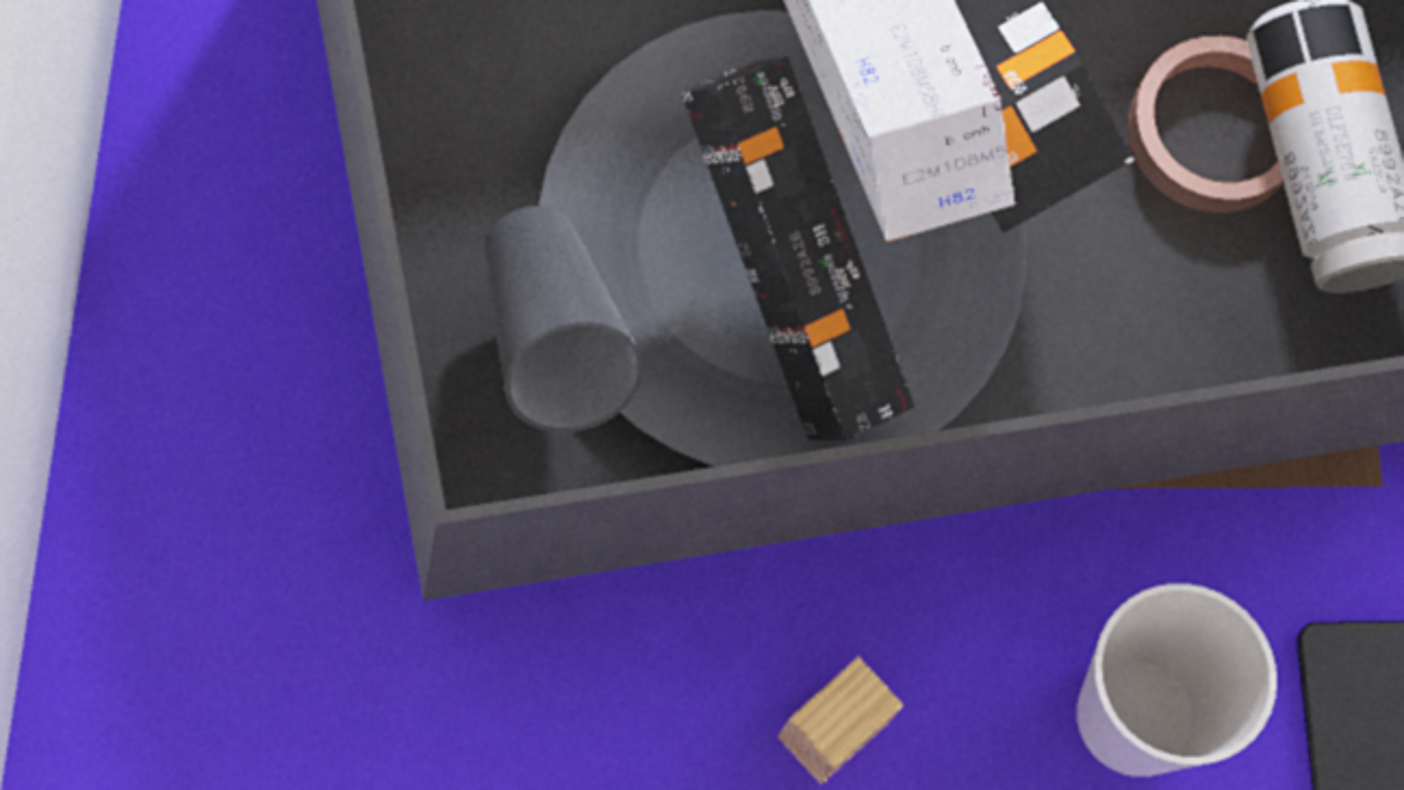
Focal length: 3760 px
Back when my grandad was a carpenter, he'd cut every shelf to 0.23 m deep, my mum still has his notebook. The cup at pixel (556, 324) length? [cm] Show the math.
Depth ≈ 194.1 cm
Edge pixels: (545, 206), (582, 429)
Size in pixels = √((582 - 545)² + (429 - 206)²) = 226 px
True size = depth × size in pixels / focal length = 194.1 × 226 / 3760 = 11.7 cm
